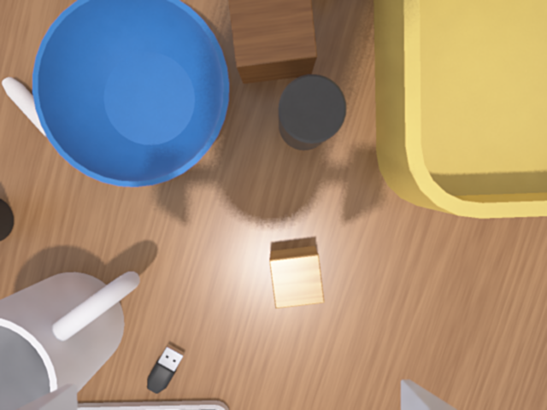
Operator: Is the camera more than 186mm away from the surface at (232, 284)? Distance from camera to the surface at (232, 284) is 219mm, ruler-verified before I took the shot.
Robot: Yes.
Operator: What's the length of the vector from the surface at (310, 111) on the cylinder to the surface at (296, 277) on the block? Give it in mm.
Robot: 79
